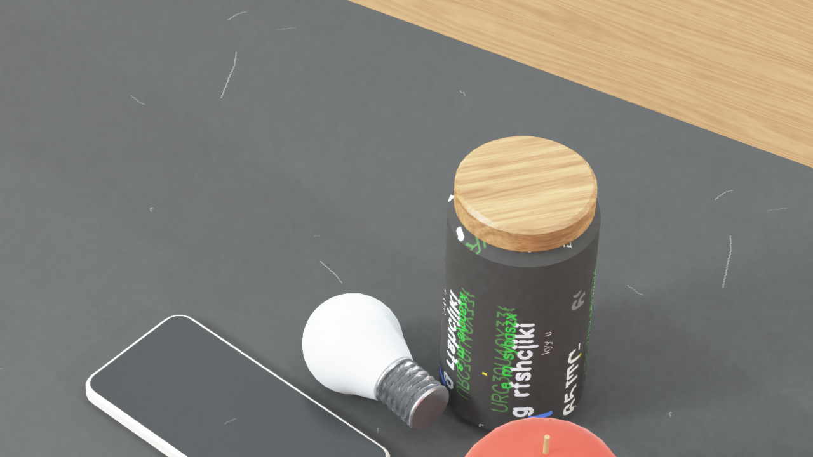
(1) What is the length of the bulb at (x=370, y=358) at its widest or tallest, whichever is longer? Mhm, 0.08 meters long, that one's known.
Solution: It's 0.08 meters long.
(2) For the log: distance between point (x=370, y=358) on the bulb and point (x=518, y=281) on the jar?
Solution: It comes to 0.1 meters.
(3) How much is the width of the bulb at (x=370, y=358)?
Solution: 0.04 meters
